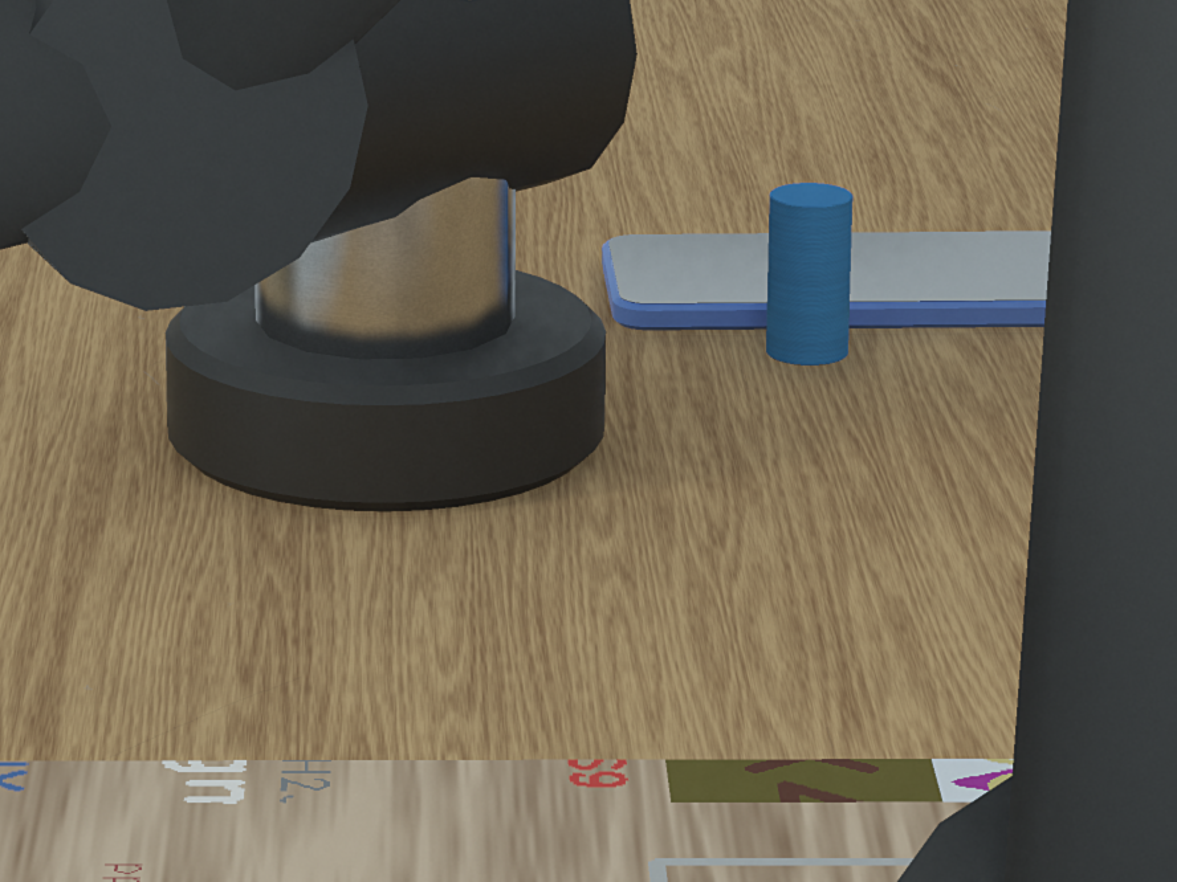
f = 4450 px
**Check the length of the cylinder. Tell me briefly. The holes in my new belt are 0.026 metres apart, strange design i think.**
It measures roughly 0.05 metres.

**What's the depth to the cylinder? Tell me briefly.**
Roughly 1.27 metres from the viewpoint.

